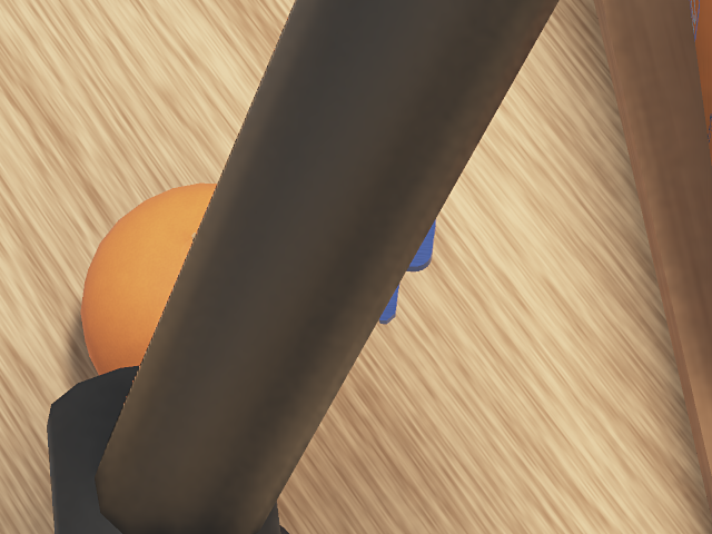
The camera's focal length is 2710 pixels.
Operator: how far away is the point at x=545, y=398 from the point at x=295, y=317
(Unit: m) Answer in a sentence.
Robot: The 3D distance between the point at x=295, y=317 and the point at x=545, y=398 comes to 0.271 m.
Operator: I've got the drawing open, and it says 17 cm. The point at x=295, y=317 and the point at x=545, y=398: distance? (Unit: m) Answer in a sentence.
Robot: From the point at x=295, y=317 to the point at x=545, y=398 it is 0.17 m.
